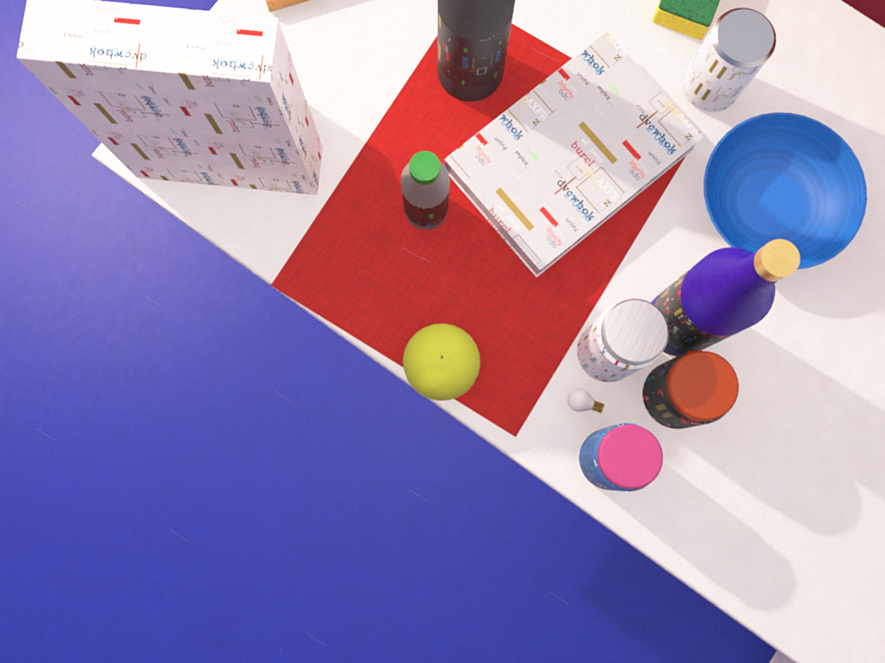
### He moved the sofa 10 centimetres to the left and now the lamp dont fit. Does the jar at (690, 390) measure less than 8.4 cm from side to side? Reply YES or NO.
YES

